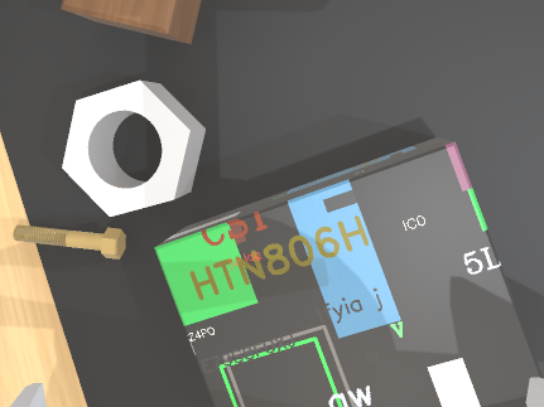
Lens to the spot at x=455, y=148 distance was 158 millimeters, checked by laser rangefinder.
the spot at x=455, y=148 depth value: 158 millimeters.
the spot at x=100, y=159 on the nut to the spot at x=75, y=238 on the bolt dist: 31 millimeters.
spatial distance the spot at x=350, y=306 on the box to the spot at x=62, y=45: 131 millimeters.
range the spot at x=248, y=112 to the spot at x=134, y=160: 43 millimeters.
